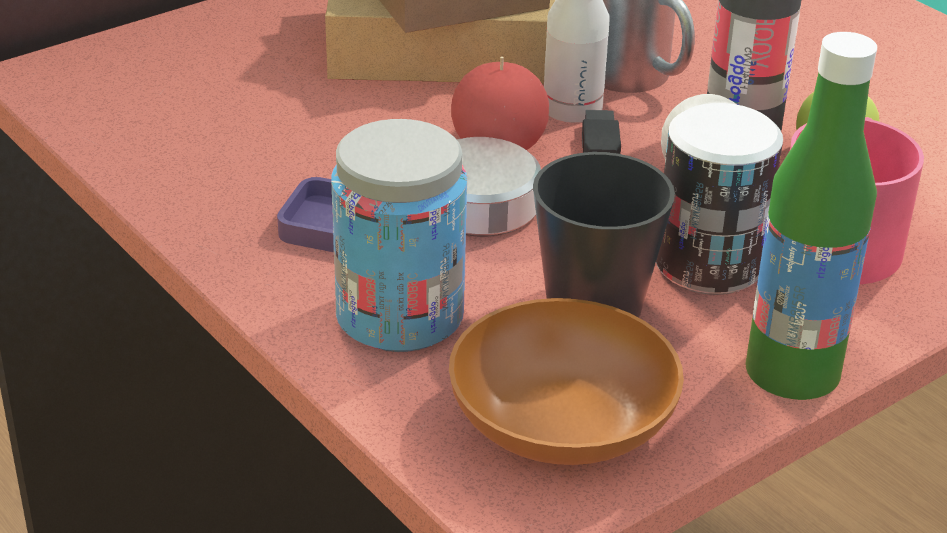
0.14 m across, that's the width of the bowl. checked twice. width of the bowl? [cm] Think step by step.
Actual span = 14.0 cm (from the question)
There's nothing to calculate: the width is 14.0 cm.
